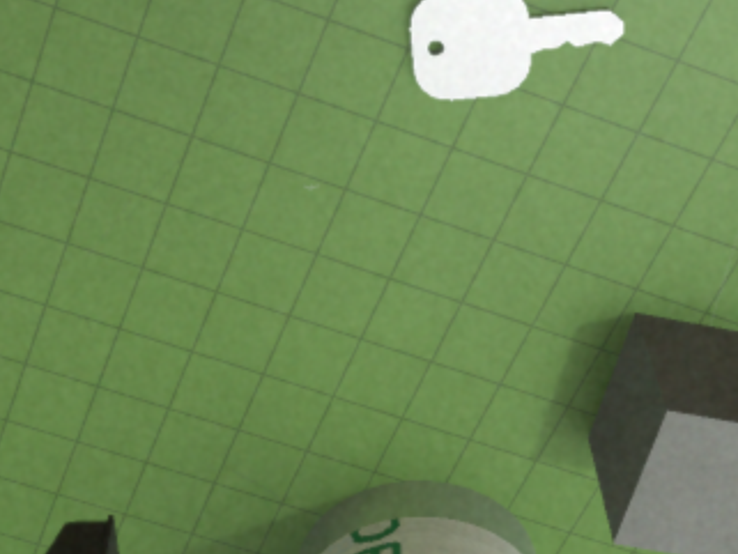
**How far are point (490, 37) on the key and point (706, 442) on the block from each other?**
10.7 centimeters.

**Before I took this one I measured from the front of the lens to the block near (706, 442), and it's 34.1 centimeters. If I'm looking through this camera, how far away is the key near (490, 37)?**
32.7 centimeters.

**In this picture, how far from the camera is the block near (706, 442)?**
34.1 centimeters.

